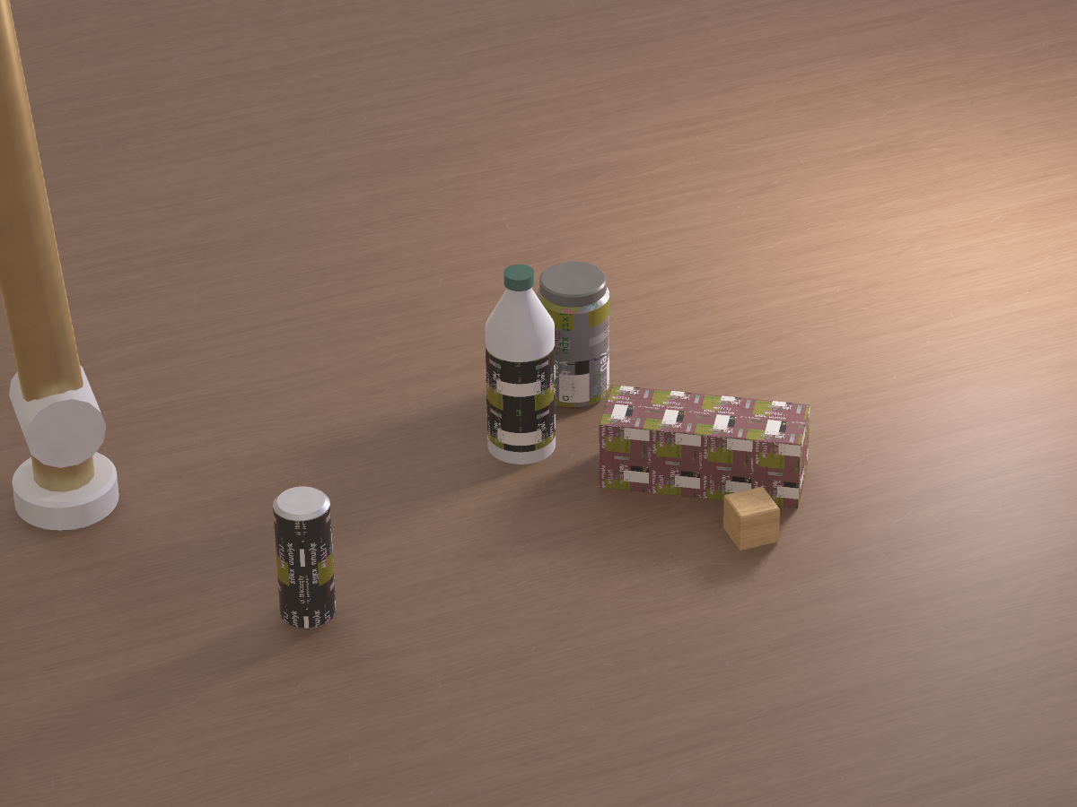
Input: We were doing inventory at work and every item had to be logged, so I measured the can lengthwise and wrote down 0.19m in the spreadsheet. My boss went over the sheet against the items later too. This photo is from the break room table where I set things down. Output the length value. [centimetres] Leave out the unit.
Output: 19
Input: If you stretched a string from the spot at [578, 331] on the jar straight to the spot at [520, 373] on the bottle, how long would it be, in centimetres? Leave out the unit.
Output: 15
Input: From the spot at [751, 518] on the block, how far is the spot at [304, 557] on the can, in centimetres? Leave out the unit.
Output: 60
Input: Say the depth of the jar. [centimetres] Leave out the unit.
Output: 464
